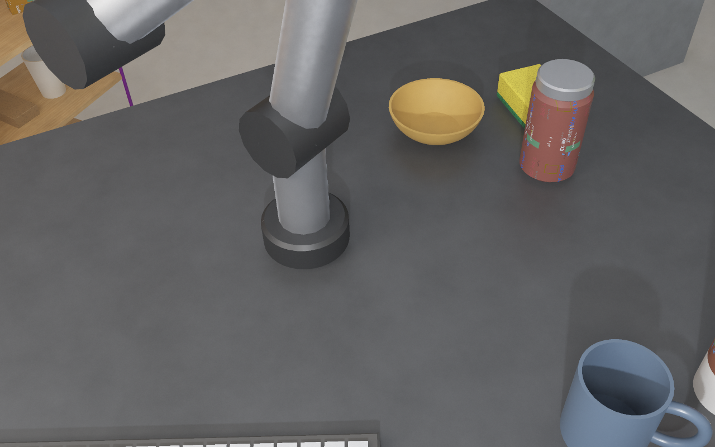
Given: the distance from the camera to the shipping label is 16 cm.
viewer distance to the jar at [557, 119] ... 76 cm
